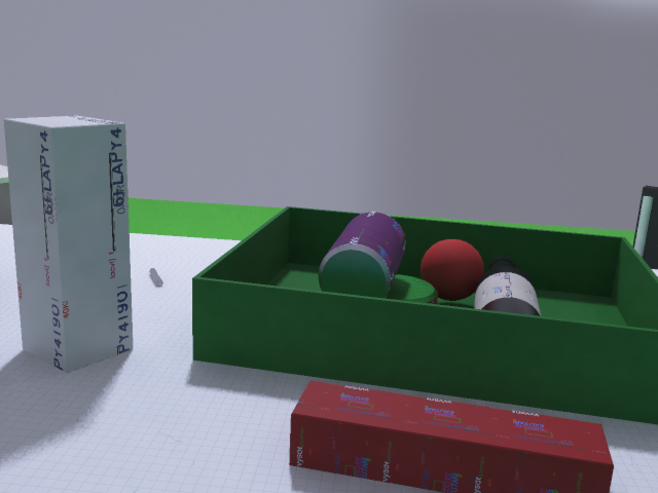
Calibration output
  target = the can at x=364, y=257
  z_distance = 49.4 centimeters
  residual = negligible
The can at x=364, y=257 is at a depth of 49.4 centimeters.
